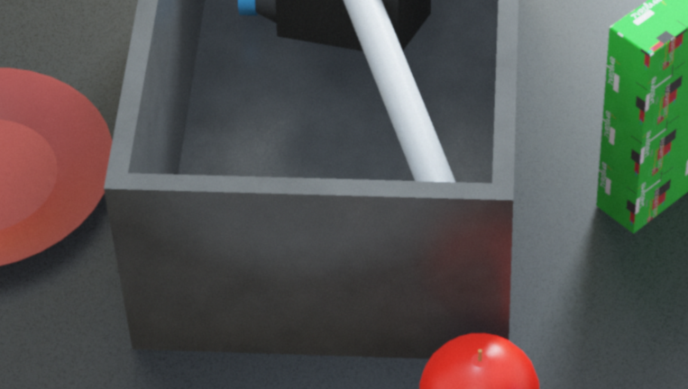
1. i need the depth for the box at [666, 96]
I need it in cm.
roughly 153 centimetres
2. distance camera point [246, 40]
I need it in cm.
roughly 176 centimetres
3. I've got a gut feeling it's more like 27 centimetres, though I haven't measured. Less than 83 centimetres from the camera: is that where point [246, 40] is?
no
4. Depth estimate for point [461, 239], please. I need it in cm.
roughly 146 centimetres
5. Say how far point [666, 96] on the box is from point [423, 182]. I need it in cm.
roughly 20 centimetres
